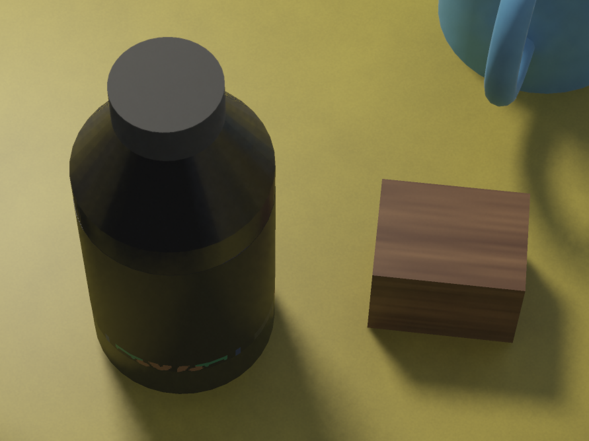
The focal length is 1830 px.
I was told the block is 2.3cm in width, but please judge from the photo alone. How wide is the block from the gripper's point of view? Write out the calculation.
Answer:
Distance ~ 53.8 cm
Endpoints: (374, 253), (525, 268)
Size in the image = sqrt((525 - 374)**2 + (268 - 253)**2) = 152 px
True size = distance * size in the image / focal length = 53.8 * 152 / 1830 = 4.5 cm
